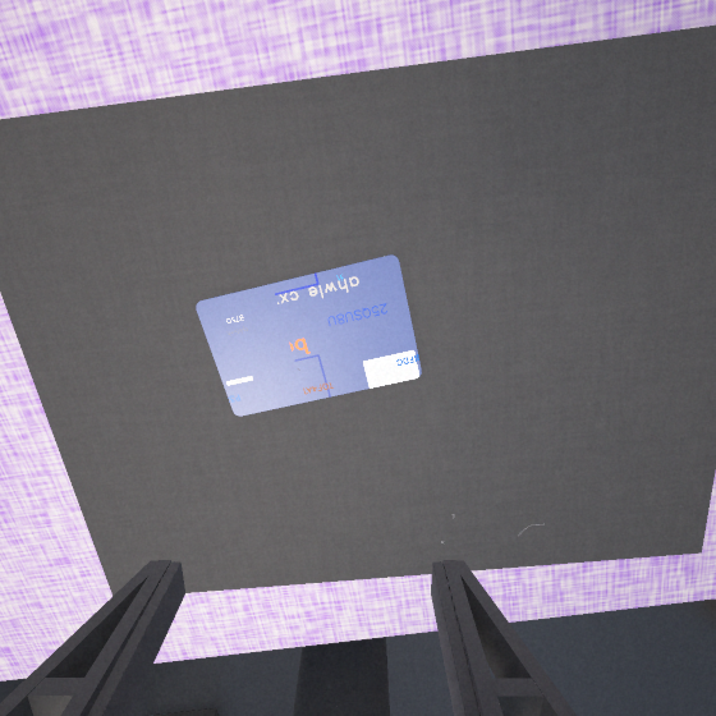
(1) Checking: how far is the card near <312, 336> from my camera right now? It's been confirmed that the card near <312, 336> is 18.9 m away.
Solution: I think there's been a mix-up: it looks like 18.9 cm, not 18.9 m.
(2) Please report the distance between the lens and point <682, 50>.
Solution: It's 15.5 cm away.
